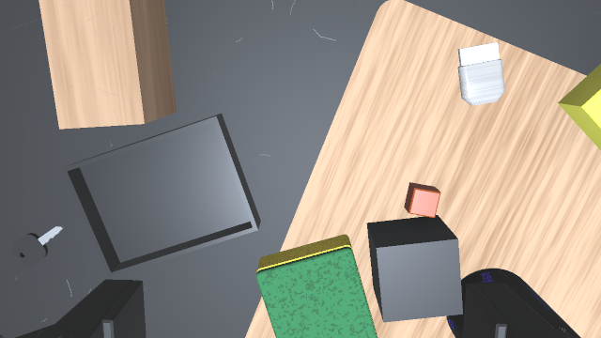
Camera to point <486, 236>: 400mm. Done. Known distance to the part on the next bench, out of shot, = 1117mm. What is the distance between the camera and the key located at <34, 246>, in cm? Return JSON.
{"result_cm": 40.2}
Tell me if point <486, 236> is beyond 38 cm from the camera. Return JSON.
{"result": true}
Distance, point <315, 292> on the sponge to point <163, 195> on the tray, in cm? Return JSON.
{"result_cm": 13.8}
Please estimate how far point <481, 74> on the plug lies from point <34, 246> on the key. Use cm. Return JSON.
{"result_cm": 36.6}
